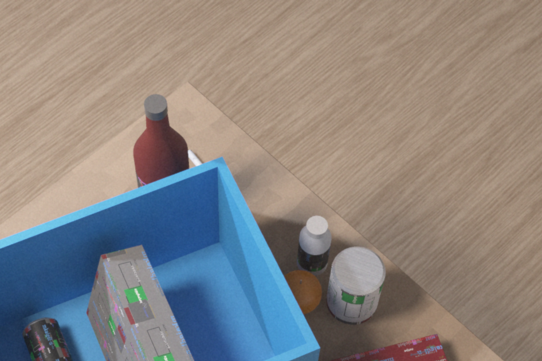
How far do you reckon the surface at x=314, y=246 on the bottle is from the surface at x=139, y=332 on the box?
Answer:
30 centimetres
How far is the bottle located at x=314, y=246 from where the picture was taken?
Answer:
160 centimetres
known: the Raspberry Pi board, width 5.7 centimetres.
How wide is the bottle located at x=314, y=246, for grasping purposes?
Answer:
4 centimetres
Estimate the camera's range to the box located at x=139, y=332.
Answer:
145 centimetres
